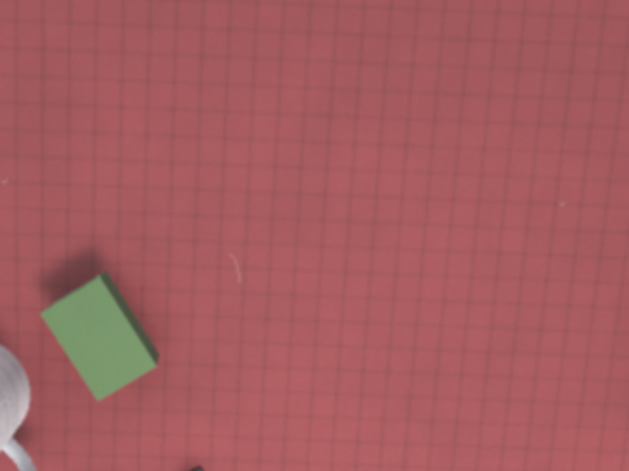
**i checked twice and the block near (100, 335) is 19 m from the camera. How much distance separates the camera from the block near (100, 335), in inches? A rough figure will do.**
It looks closer to 19 inches, so I'd double-check that 19 m.

